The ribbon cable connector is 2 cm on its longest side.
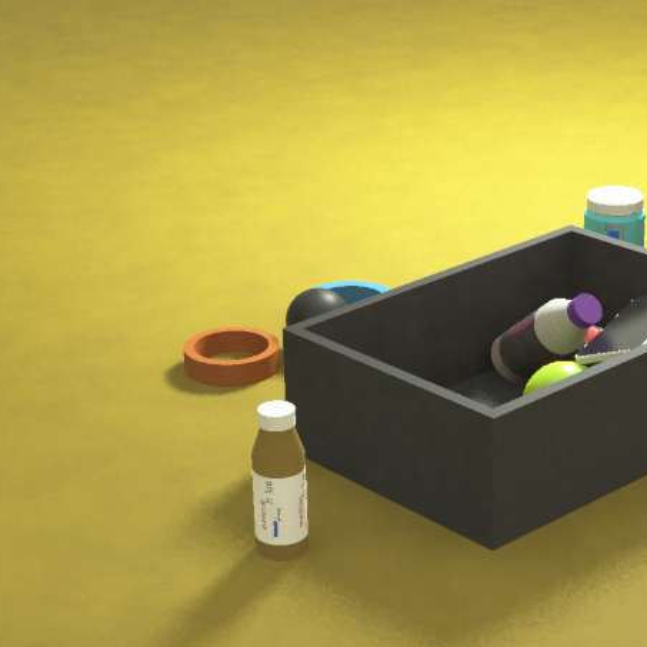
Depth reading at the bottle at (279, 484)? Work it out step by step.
Physical size: about 13.3 cm
Edges: (276, 401), (282, 560)
Apparent size = sqrt((282 - 276)^2 + (560 - 401)^2) = 159 px
Focal length: about 1880 px
Depth = focal length * physical size / apparent size = 1880 * 13.3 / 159 = 157.3 cm
